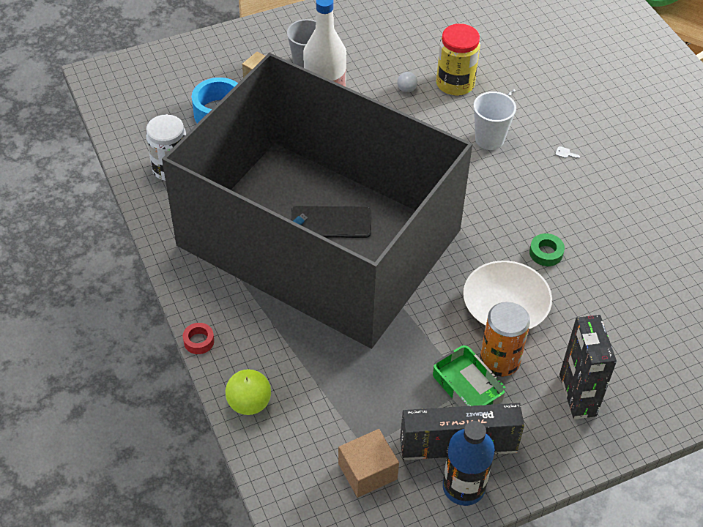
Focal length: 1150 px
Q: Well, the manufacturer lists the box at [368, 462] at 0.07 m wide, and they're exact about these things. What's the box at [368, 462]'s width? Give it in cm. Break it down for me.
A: True span = 7.0 cm (from the question)
There's nothing to calculate: the width is 7.0 cm.
